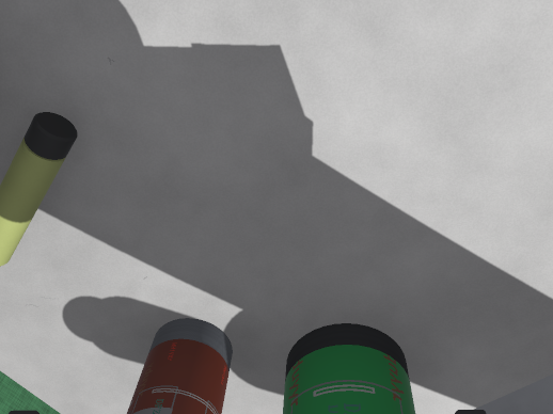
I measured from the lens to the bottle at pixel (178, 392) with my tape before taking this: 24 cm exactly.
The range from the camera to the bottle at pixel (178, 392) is 24 cm.
